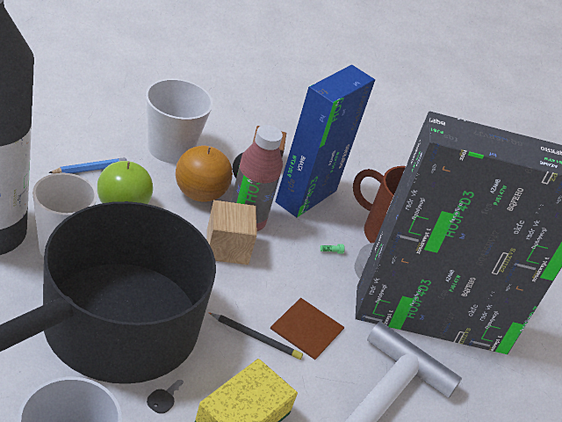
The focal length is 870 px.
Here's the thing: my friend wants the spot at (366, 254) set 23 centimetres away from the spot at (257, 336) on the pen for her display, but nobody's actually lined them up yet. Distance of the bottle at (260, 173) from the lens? 102.1 centimetres
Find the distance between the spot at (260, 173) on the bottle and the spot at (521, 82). 69.3 centimetres
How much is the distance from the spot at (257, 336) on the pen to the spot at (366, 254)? 19.5 centimetres
